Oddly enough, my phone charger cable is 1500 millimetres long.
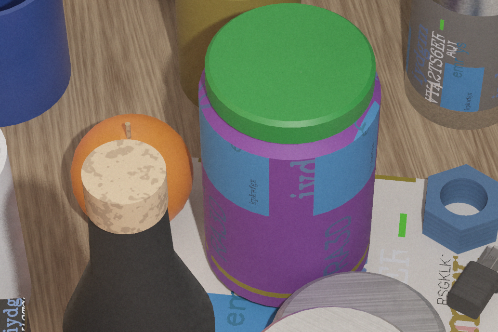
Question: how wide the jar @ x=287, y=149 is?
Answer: 82 millimetres.

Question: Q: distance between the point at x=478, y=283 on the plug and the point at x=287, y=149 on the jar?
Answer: 146 millimetres.

